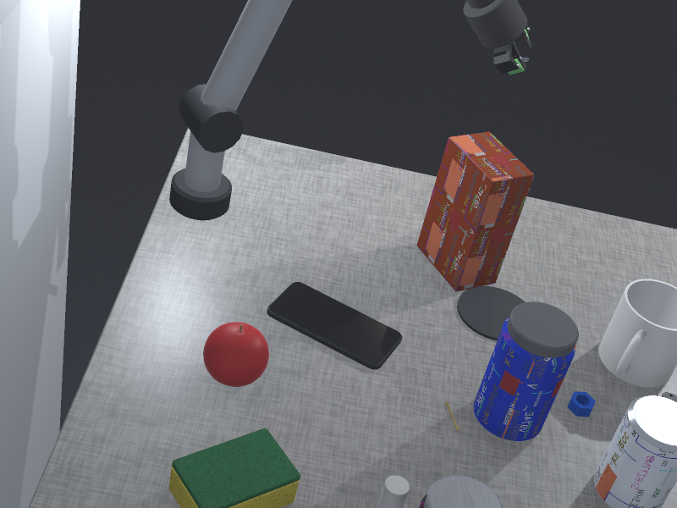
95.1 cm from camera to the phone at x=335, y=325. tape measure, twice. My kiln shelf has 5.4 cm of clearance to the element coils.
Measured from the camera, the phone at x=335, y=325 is 95.1 cm away.
